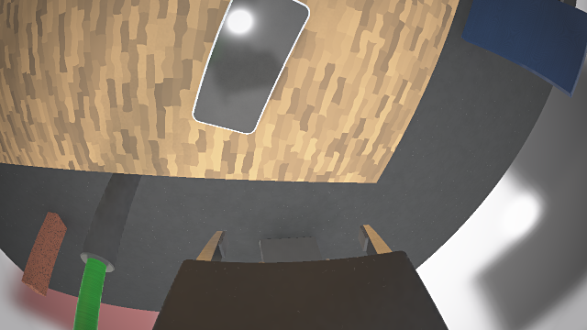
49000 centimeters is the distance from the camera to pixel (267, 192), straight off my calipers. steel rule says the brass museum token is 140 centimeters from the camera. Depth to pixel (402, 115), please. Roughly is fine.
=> around 29 centimeters
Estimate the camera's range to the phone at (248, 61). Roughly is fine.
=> around 20 centimeters
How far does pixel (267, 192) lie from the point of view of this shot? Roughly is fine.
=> That 49000 centimeters doesn't fit this picture. I'd estimate 162 centimeters.
